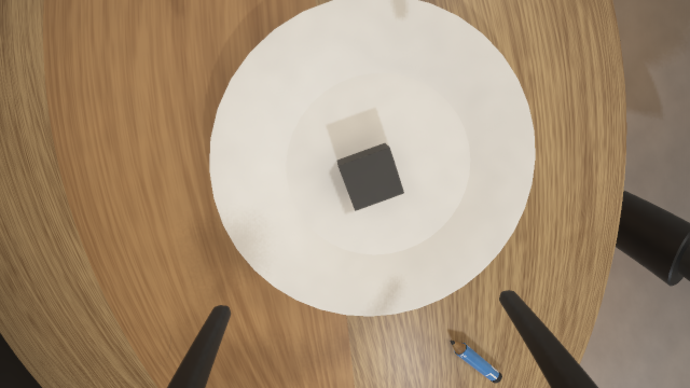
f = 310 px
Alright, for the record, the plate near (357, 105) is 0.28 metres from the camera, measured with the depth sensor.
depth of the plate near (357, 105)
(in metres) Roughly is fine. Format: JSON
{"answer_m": 0.28}
